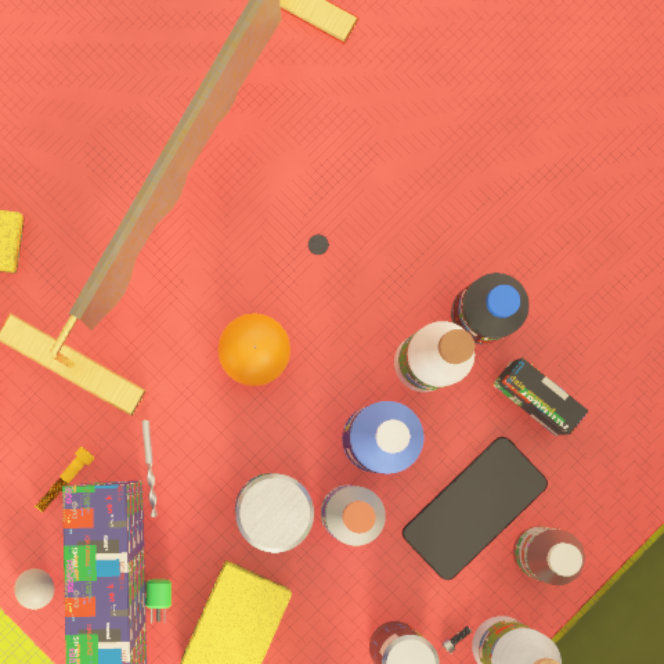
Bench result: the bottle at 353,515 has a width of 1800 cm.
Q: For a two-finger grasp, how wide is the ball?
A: 4 cm
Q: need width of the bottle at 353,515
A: That 1800 cm doesn't fit this picture. I'd estimate 6 cm.
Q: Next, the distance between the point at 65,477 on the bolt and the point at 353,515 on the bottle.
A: 30 cm
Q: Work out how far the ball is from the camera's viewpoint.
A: 154 cm
